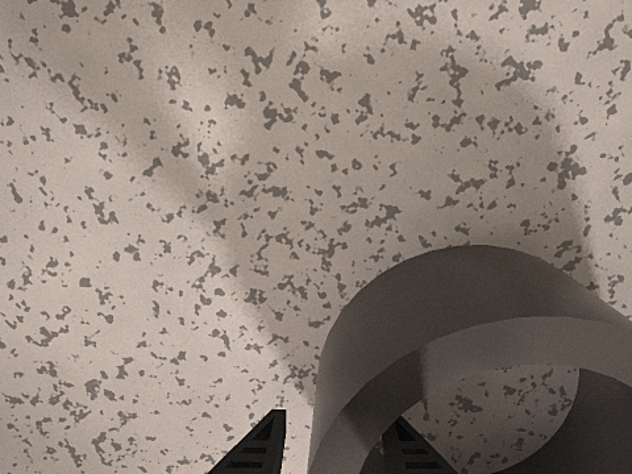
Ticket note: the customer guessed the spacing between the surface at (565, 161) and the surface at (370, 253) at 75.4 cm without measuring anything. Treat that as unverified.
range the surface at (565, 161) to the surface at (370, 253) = 6.2 cm
